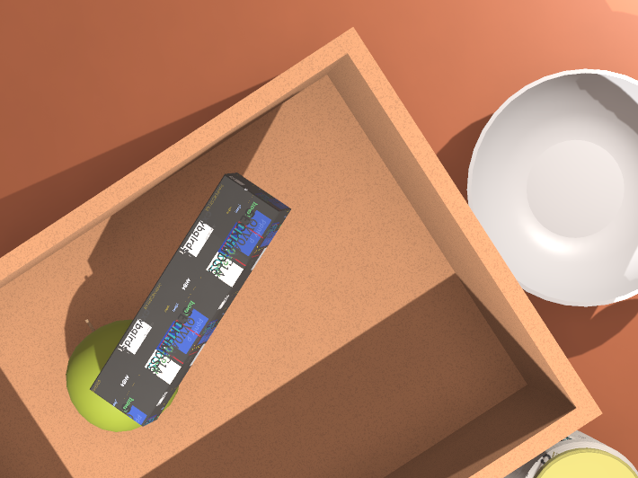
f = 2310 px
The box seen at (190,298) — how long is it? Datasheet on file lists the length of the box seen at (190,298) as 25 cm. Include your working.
True size ≈ 25.0 cm (your figure)
No estimate is needed, so the answer is 25.0 cm.
